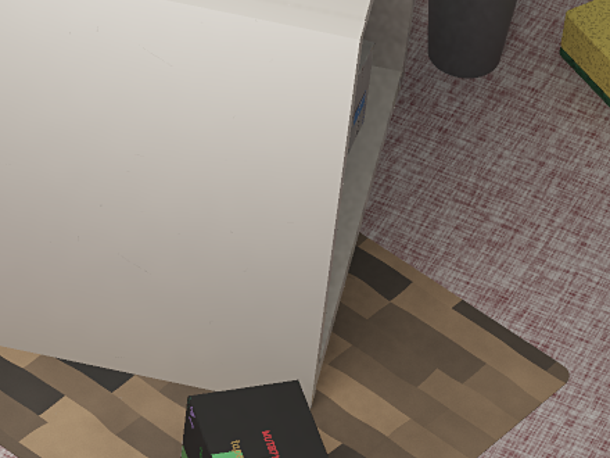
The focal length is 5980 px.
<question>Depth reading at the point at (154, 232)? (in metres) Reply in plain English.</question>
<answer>About 3.41 metres.</answer>
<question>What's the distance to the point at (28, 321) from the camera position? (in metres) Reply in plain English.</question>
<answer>3.48 metres or so.</answer>
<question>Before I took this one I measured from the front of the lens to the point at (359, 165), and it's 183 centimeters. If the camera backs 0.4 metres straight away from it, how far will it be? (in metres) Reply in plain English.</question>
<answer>That comes to 2.23 metres.</answer>
